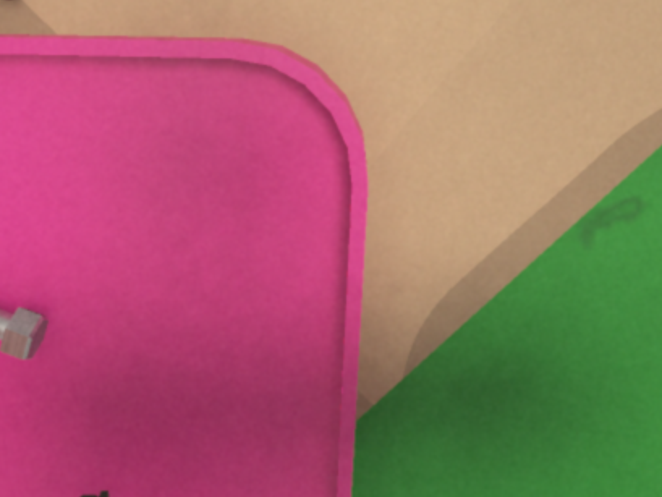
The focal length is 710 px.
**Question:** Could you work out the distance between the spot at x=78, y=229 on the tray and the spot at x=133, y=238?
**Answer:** 15 millimeters

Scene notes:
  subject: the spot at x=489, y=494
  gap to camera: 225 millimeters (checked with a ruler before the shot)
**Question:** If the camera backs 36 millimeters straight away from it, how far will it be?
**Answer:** 261 millimeters

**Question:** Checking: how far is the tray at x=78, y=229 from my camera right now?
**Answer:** 194 millimeters

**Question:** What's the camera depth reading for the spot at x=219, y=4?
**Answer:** 176 millimeters

